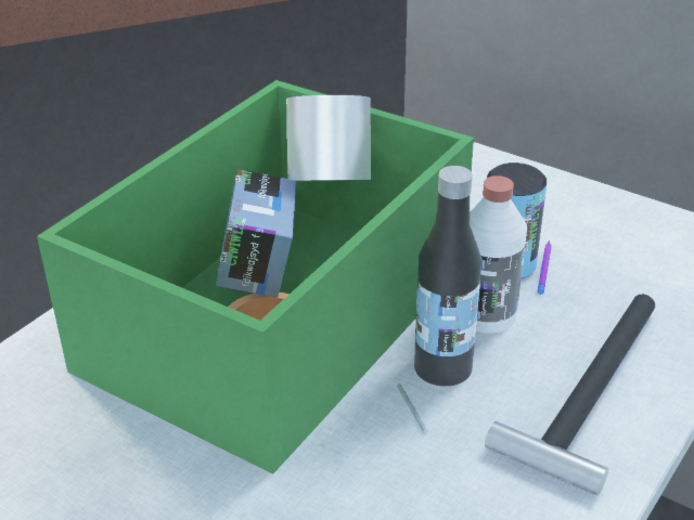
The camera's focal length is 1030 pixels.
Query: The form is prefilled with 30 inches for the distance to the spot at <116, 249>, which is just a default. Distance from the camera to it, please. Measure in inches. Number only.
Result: 41.2
